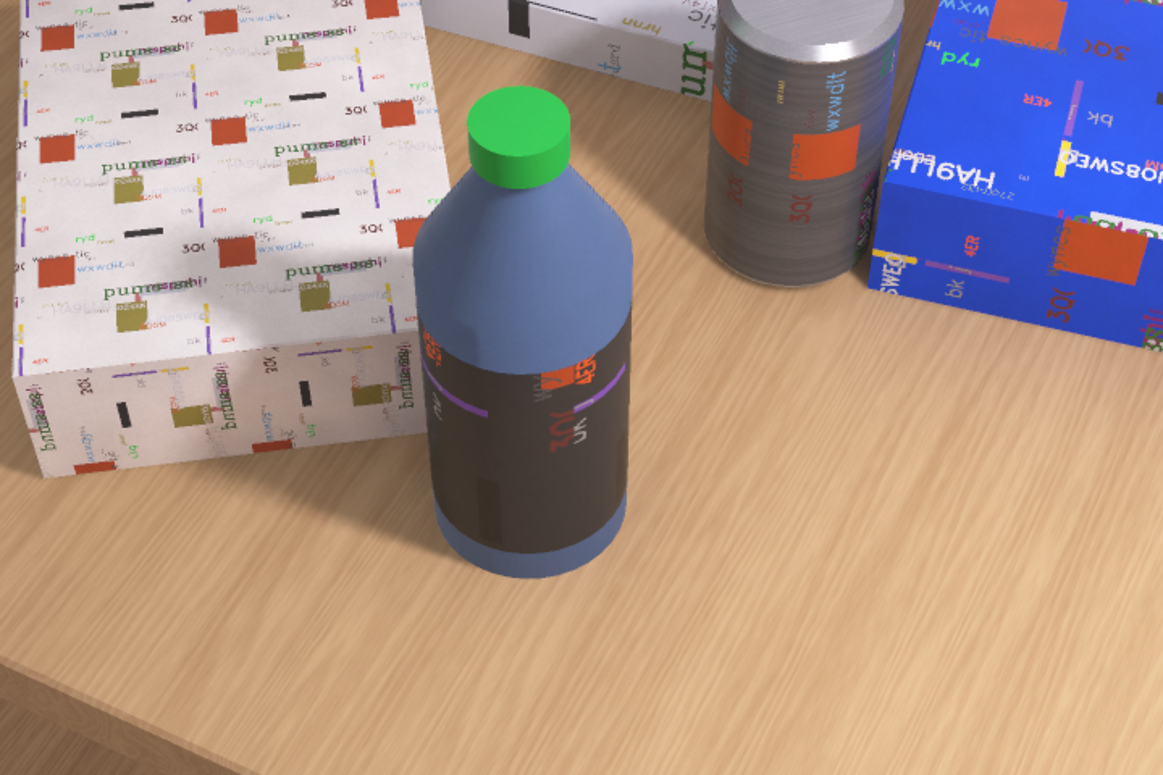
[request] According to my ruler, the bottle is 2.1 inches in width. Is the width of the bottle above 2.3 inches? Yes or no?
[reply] No.
